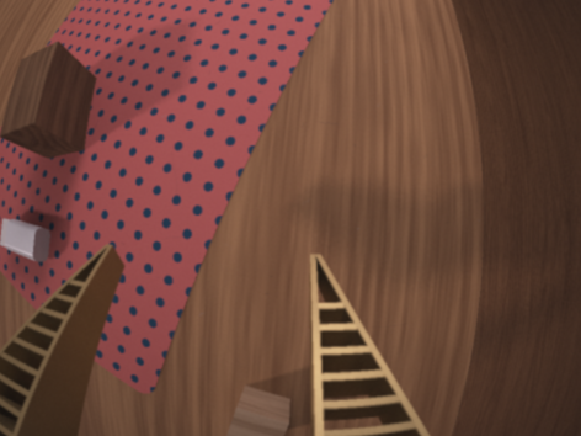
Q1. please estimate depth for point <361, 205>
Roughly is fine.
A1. 6 inches.

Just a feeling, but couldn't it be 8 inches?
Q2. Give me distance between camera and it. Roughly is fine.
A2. 6 inches.

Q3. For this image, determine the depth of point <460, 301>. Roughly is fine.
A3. 6 inches.

